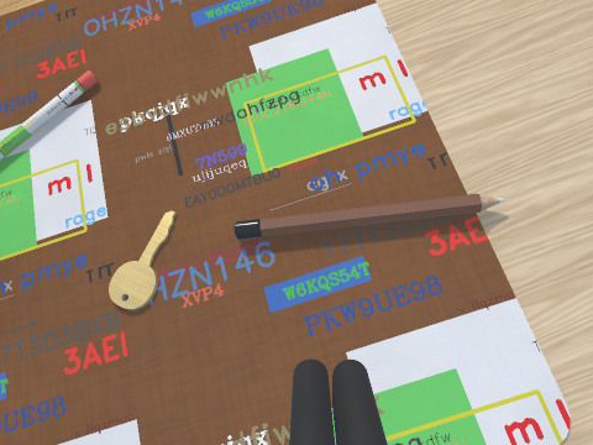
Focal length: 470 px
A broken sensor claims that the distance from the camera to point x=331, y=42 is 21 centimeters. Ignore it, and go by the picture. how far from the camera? 30.5 centimeters.
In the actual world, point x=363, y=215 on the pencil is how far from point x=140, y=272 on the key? 12.8 centimeters.
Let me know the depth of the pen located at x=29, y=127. 30.9 centimeters.
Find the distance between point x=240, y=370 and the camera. 24.2 centimeters.
